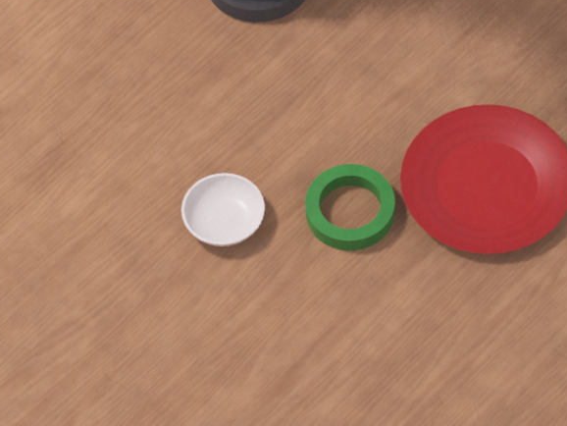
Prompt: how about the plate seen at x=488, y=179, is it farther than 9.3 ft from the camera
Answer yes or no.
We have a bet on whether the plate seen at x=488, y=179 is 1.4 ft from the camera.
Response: yes

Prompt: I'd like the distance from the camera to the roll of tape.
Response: 13.7 ft from the camera.

